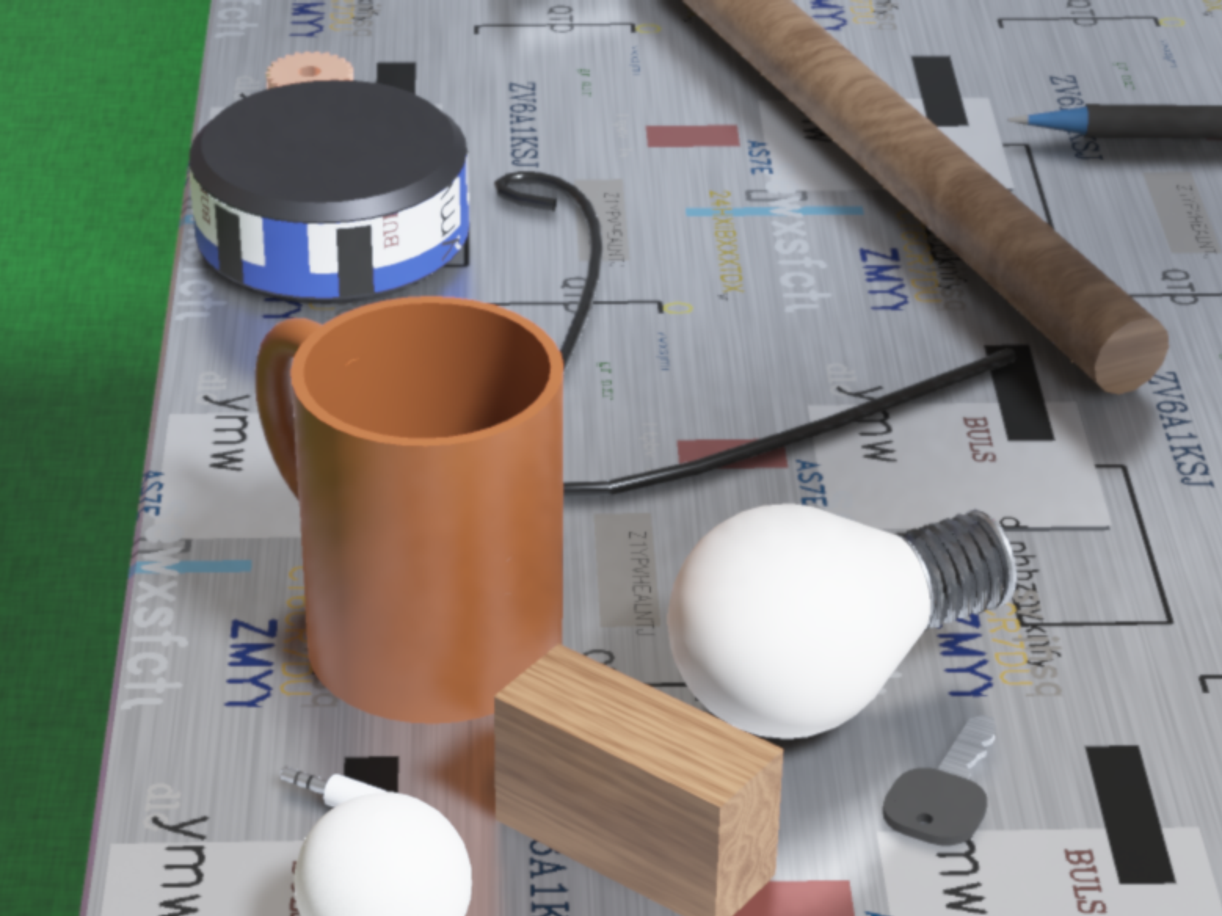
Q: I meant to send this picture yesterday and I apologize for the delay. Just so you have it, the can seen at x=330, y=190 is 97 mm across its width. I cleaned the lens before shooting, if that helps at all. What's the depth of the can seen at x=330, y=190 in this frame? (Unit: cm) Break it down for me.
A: Real size = 9.7 cm (as stated)
Edge pixels: (192, 192), (468, 192)
Apparent size = 468 - 192 = 276 px
Focal length ≈ 3060 px
Depth = focal length × real size / apparent size = 3060 × 9.7 / 276 = 107.5 cm
